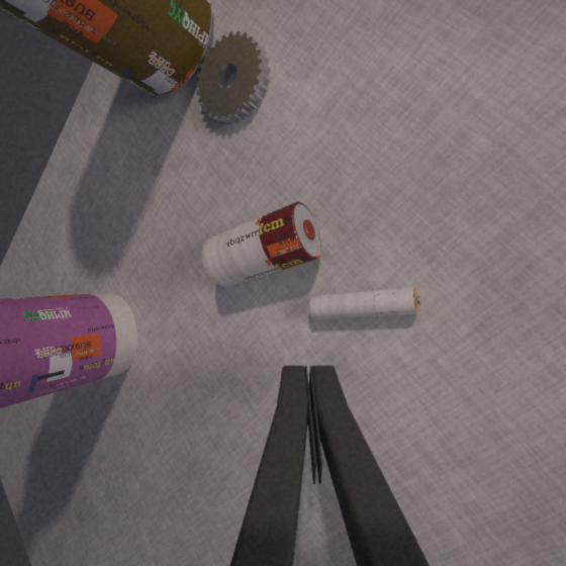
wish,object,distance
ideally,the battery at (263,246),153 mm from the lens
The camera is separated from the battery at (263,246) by 139 mm.
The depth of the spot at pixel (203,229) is 188 mm.
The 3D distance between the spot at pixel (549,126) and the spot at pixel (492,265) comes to 49 mm.
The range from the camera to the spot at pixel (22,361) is 162 mm.
